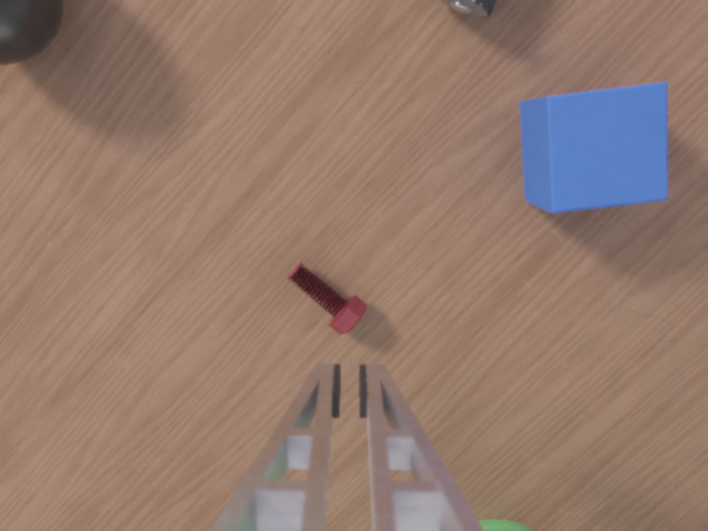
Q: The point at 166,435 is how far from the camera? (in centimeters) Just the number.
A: 22
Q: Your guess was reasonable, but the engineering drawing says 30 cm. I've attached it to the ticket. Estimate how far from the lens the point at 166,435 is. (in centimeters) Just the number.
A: 30
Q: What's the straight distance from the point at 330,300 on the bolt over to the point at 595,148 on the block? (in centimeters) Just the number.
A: 12.7
